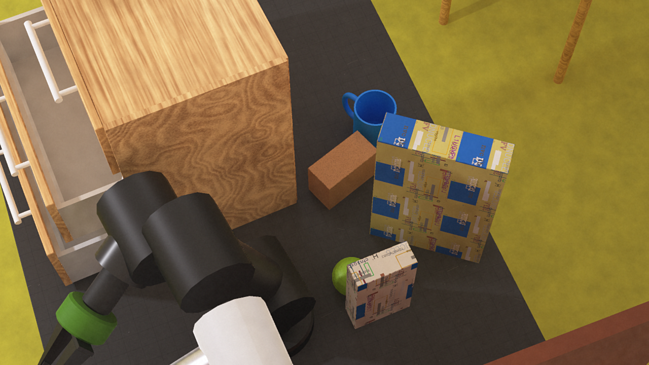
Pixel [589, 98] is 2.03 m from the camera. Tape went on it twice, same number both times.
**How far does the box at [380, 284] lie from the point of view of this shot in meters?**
About 1.07 m.

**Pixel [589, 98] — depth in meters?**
2.03 m.

